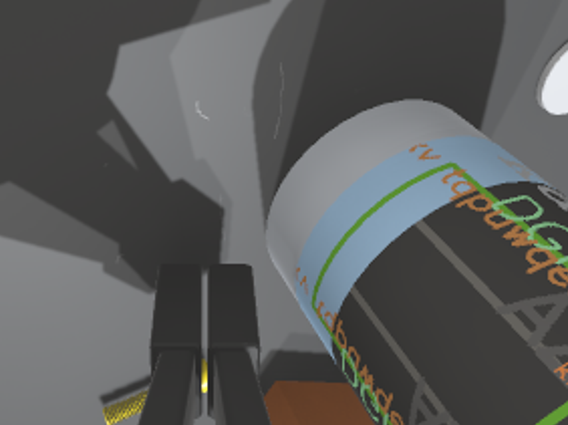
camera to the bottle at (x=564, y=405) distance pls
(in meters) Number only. 0.09
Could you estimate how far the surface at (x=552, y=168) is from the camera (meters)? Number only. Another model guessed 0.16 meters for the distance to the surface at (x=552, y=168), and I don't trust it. 0.18
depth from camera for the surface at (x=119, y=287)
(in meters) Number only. 0.13
